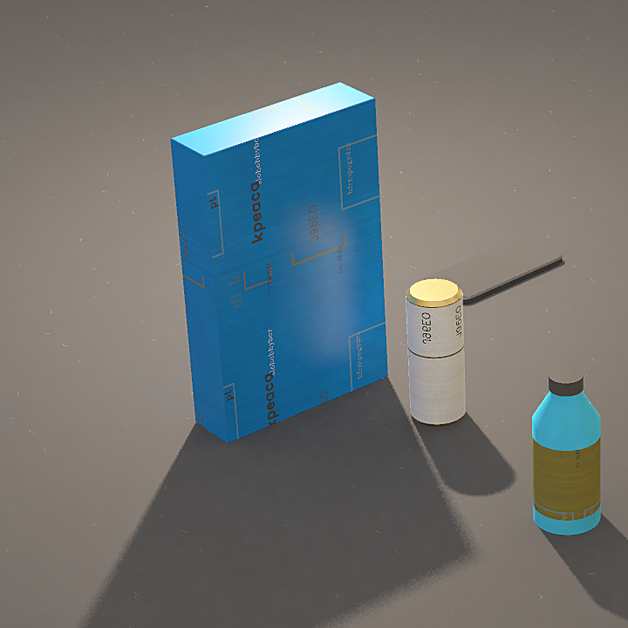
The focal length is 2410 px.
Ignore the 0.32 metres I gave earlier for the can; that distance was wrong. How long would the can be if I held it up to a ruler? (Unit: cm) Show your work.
Distance from the camera ≈ 226.1 cm
Opposite edges: (433, 279), (437, 425)
Span in pixels = √((437 − 433)² + (425 − 279)²) = 146 px
Real span = distance from the camera × span in pixels / focal length = 226.1 × 146 / 2410 = 13.7 cm
